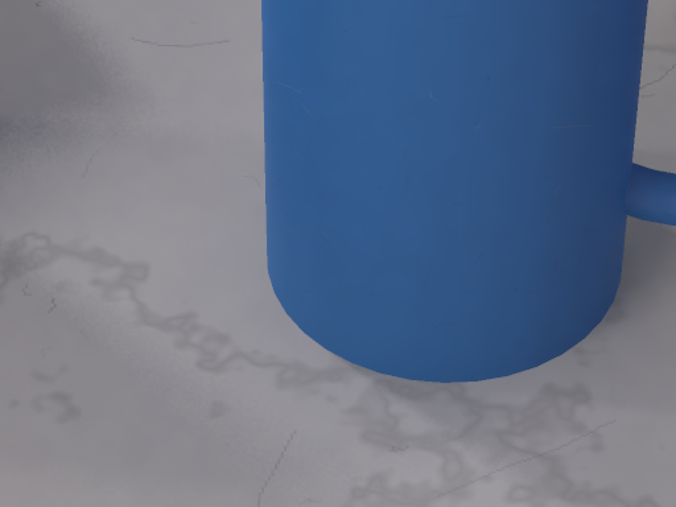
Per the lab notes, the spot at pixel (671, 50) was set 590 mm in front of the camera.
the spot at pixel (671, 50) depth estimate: 590 mm
